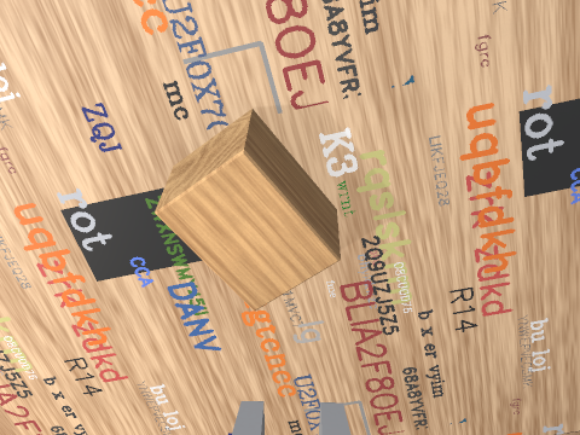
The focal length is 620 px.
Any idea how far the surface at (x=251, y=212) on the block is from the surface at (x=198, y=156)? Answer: Approx. 1.6 inches
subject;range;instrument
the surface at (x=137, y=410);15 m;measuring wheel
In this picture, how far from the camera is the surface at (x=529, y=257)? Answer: Approx. 12.4 inches
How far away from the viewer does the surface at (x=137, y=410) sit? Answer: 15 m can't be right. It looks like about 14.9 inches.
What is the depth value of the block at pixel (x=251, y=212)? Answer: Approx. 9.9 inches
